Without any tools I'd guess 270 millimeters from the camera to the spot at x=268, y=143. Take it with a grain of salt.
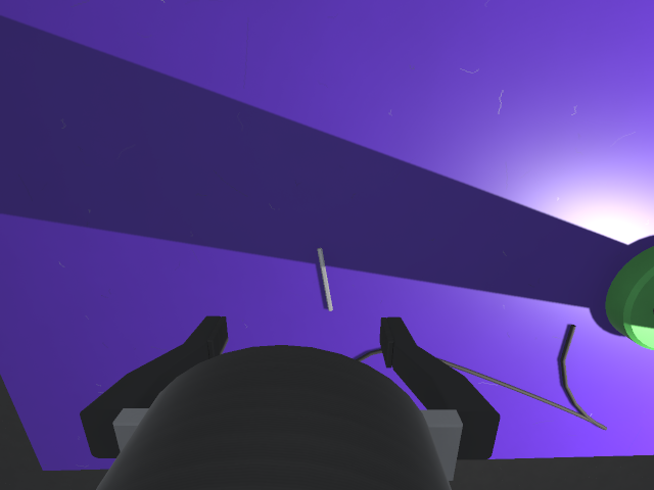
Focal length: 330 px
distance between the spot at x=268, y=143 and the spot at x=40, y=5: 156 millimeters.
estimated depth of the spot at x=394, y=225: 246 millimeters.
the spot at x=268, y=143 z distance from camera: 225 millimeters.
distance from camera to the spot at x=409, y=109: 219 millimeters.
